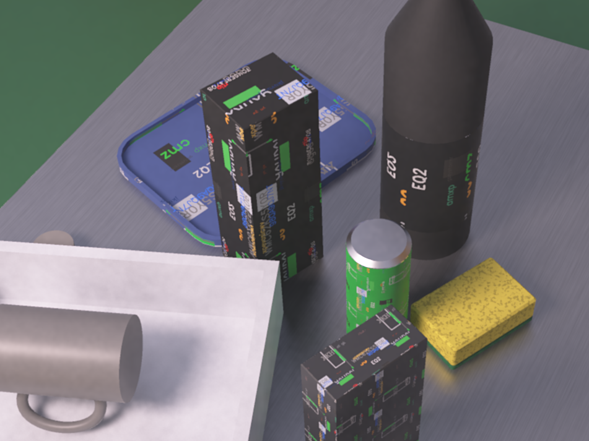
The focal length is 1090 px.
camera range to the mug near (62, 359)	34 inches
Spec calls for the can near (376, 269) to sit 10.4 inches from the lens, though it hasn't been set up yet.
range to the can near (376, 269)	34.1 inches
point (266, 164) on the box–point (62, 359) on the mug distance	9 inches
